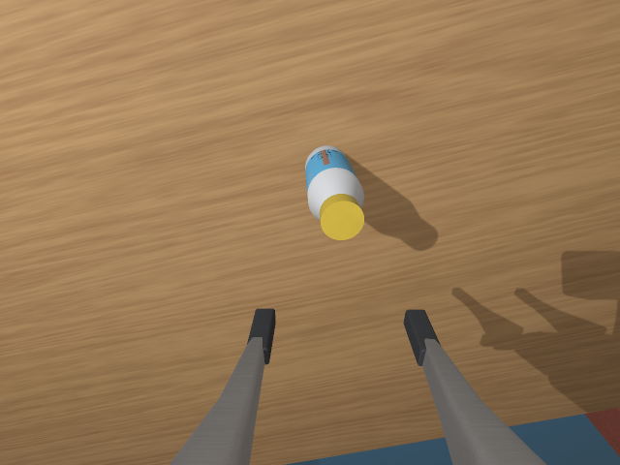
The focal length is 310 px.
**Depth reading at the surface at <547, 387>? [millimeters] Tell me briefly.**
About 514 millimetres from the camera.

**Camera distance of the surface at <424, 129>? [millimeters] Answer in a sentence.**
The depth is 305 millimetres.

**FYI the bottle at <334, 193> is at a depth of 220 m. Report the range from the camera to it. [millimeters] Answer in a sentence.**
That 220 m doesn't fit this picture. I'd estimate 220 millimetres.

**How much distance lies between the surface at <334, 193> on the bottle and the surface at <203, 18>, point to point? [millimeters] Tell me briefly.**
Around 184 millimetres.

